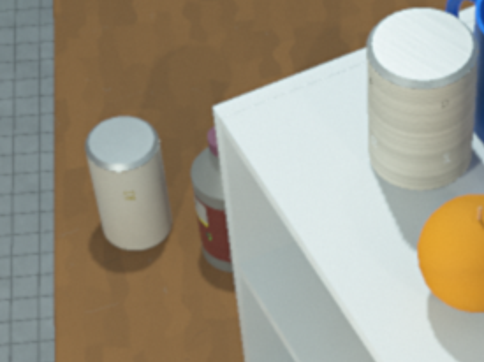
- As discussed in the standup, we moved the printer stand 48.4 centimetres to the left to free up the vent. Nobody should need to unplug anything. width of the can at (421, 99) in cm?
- 7 centimetres.
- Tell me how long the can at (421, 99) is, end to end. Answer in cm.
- 12.5 centimetres.
